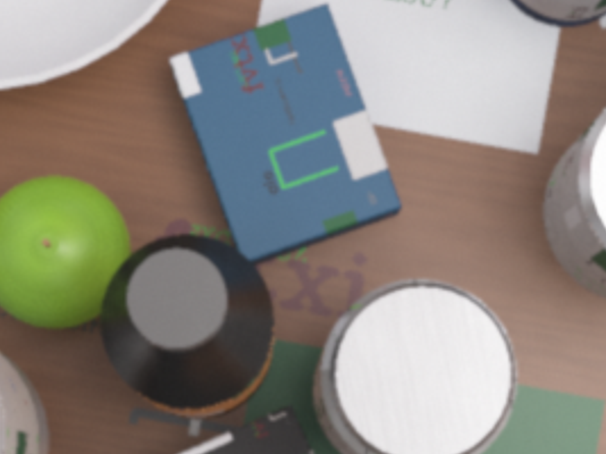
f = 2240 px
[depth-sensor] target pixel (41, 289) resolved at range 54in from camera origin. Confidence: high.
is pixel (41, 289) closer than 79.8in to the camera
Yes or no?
Yes
